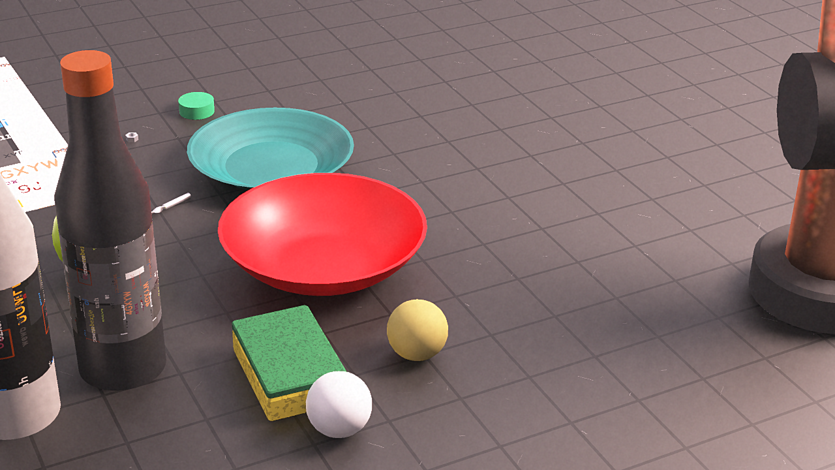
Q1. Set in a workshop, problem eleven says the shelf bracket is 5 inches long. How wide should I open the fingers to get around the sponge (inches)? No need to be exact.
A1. 2

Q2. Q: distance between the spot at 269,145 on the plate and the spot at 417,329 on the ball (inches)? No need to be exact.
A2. 13

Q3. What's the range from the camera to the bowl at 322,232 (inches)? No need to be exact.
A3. 44

